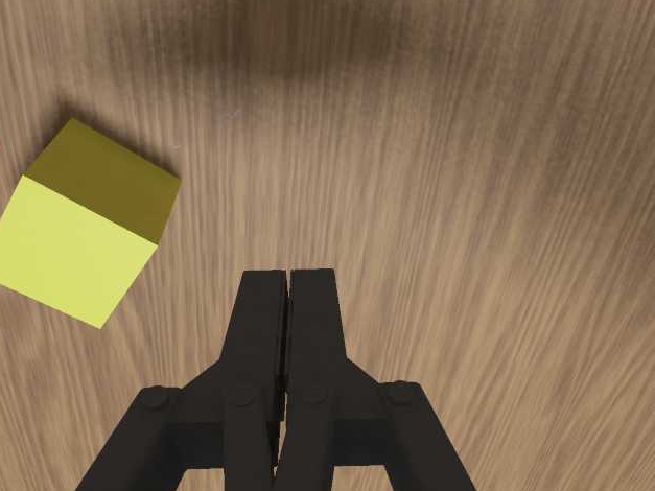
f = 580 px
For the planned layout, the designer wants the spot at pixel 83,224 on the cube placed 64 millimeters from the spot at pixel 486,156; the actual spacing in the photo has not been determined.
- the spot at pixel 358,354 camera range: 274 millimeters
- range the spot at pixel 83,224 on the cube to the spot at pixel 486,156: 142 millimeters
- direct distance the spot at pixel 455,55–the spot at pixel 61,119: 138 millimeters
